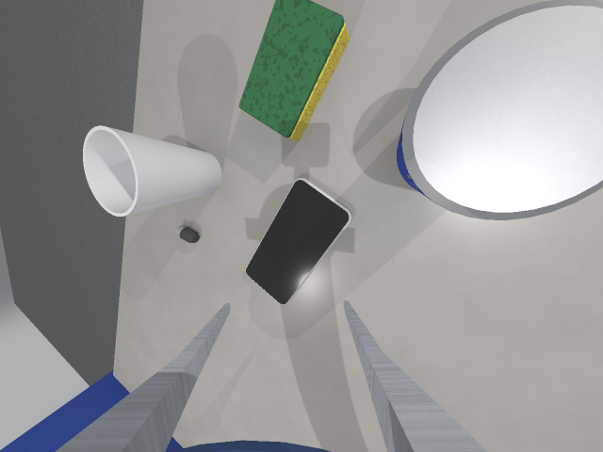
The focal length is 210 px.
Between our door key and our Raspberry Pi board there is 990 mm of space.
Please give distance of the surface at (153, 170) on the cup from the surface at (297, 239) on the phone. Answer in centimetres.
approx 14.9 cm
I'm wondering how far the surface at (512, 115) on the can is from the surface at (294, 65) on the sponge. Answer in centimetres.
Estimated: 16.1 cm.
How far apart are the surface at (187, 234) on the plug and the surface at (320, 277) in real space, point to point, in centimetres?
That's roughly 19.2 cm.
